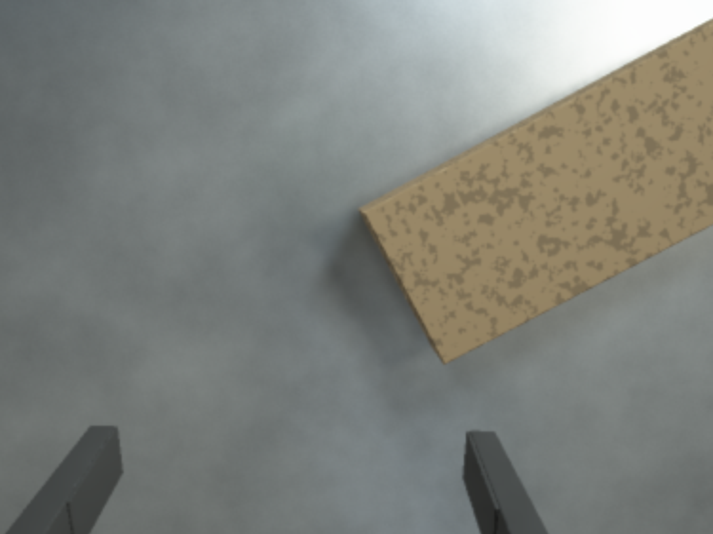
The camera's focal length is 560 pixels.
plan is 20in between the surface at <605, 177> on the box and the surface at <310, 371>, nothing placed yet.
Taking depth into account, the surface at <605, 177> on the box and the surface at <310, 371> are 6in apart.
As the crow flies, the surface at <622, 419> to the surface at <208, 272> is 8in.
